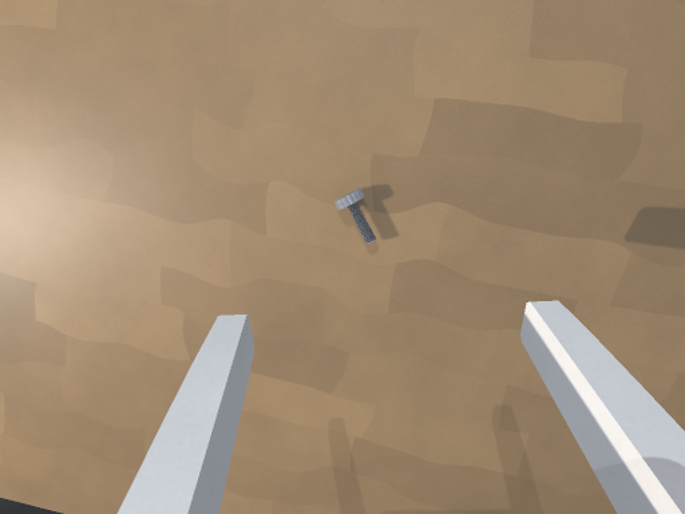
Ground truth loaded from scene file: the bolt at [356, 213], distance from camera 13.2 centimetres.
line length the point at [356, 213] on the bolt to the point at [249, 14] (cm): 6.5
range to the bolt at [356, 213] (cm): 13.2
